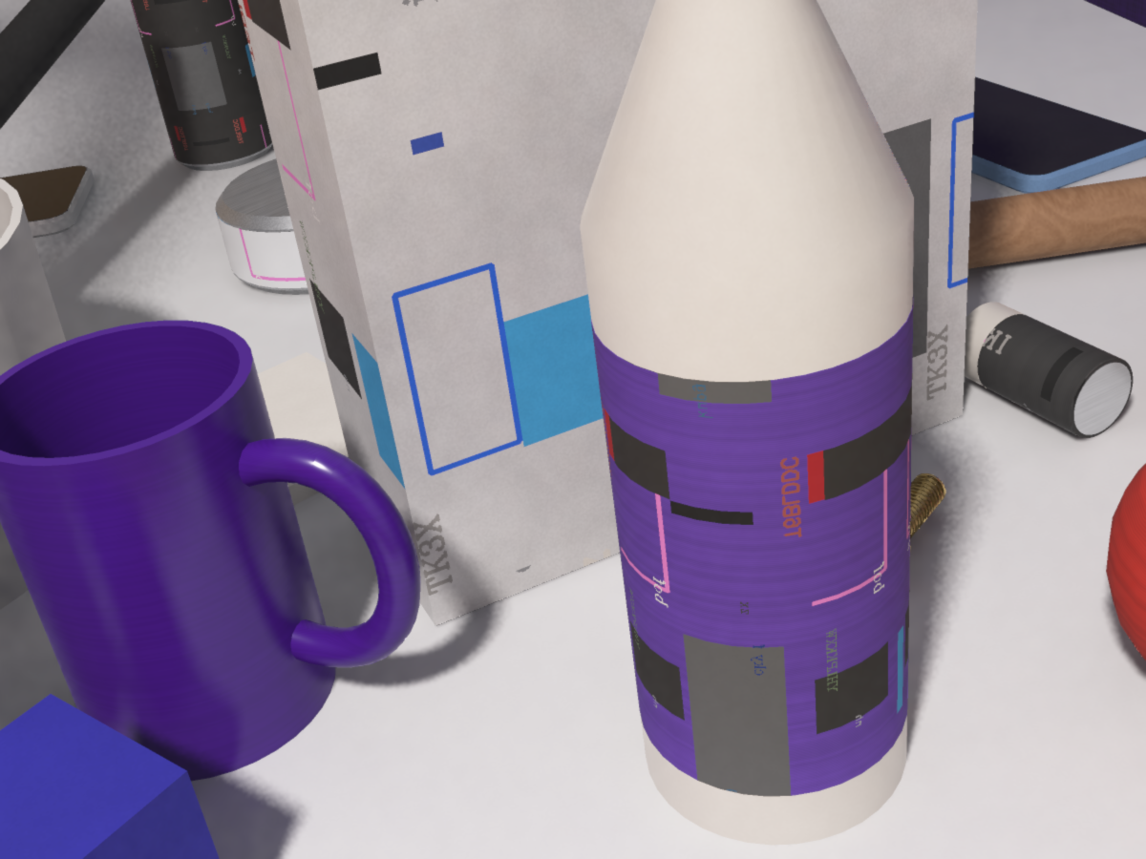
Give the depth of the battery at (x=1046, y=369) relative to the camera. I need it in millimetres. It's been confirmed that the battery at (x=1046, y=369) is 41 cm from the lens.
410 mm
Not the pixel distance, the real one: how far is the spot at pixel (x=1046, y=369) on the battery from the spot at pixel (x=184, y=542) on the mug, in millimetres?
254 mm
